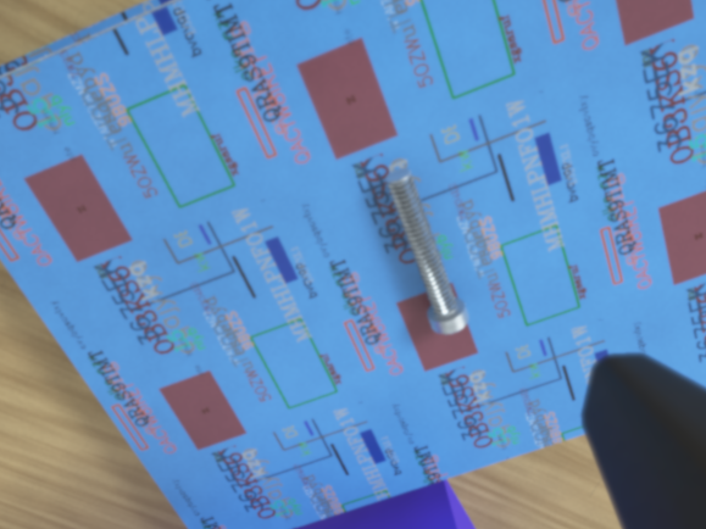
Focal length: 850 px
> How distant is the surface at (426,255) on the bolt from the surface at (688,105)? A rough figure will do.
Approximately 5 cm
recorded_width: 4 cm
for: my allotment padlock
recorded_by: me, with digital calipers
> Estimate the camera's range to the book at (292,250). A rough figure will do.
Approximately 17 cm
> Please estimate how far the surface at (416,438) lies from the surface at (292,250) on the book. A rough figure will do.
Approximately 6 cm
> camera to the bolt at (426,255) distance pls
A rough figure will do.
Approximately 16 cm
